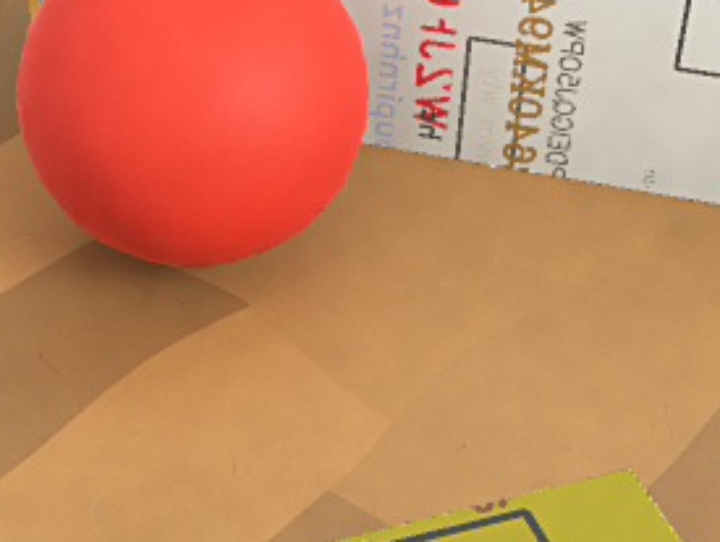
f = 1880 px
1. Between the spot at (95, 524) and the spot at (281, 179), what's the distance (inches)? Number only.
3
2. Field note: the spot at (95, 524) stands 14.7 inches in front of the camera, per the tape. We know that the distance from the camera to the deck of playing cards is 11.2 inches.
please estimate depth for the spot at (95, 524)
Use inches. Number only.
14.7
